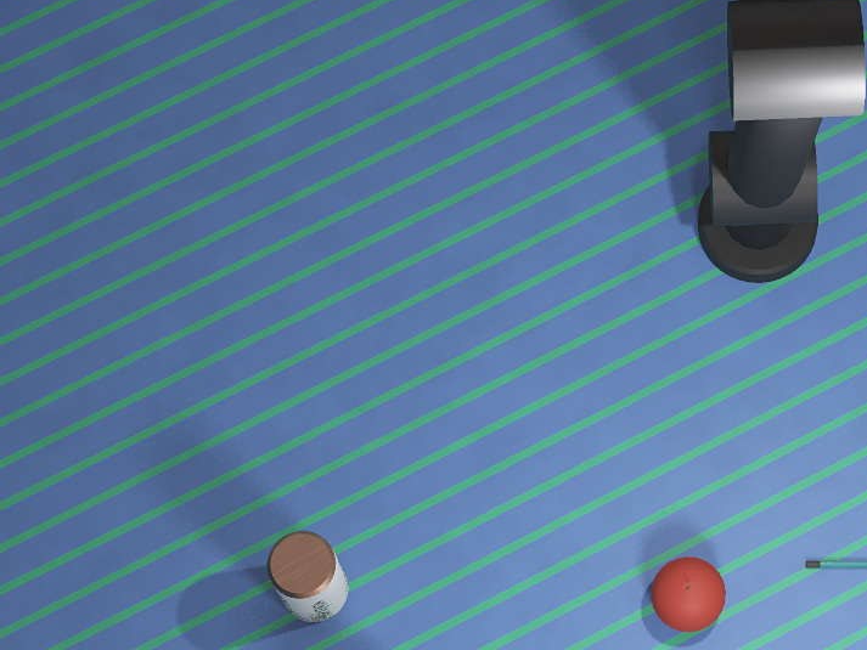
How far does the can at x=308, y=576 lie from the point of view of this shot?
Roughly 2.66 m from the viewpoint.

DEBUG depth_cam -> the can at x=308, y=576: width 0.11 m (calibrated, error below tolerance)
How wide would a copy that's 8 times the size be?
Going by the figure you gave, it's 0.88 m.

